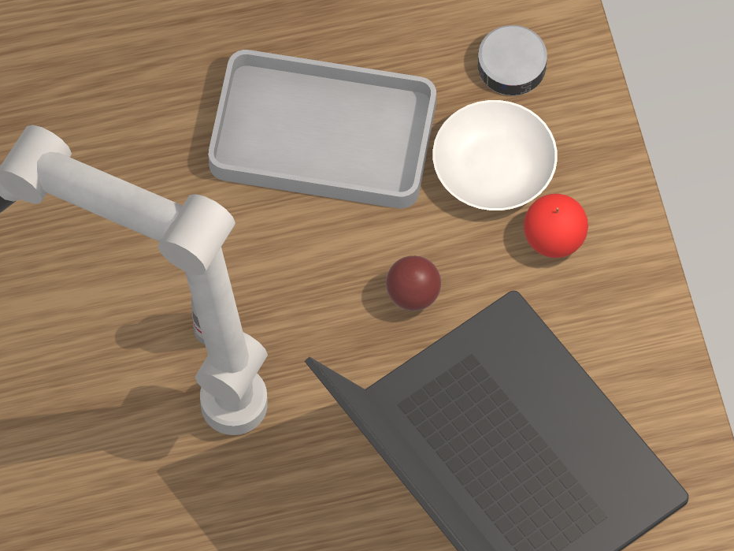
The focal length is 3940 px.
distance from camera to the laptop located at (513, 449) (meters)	4.66
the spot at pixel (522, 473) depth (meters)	4.65
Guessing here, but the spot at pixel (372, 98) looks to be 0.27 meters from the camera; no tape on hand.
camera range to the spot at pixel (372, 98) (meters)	4.88
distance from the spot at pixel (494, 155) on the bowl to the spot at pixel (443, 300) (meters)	0.21
